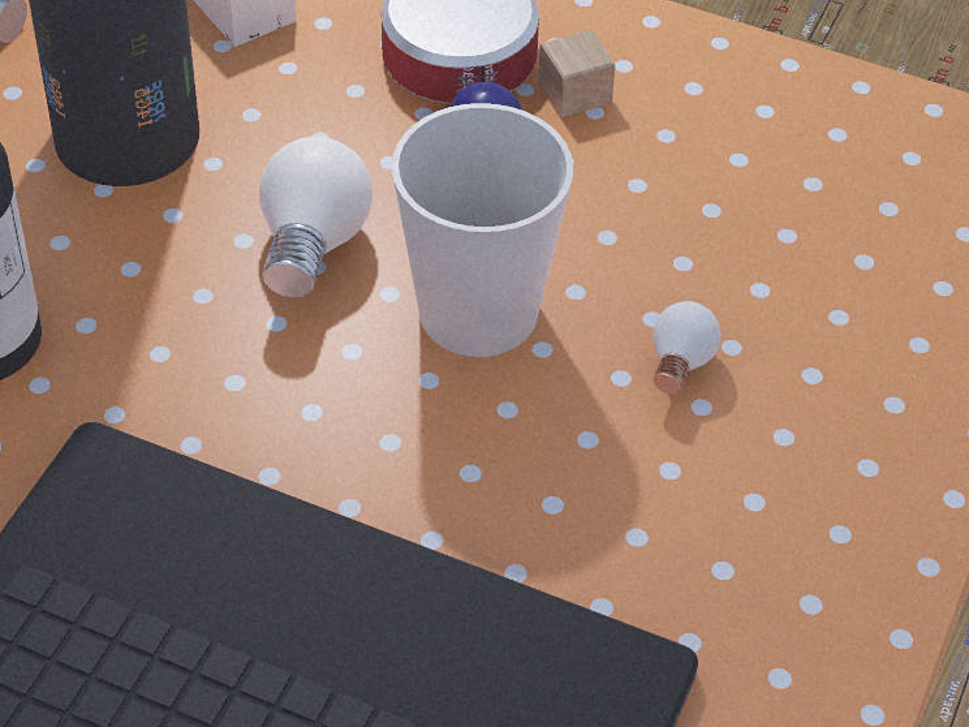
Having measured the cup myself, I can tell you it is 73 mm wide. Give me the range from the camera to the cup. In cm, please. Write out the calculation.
Real size ~ 7.3 cm (as stated)
Edge pixels: (407, 243), (563, 213)
Size in the image = sqrt((563 - 407)**2 + (243 - 213)**2) = 159 px
Focal length ~ 2120 px
Depth = focal length * real size / size in the image = 2120 * 7.3 / 159 = 97.3 cm
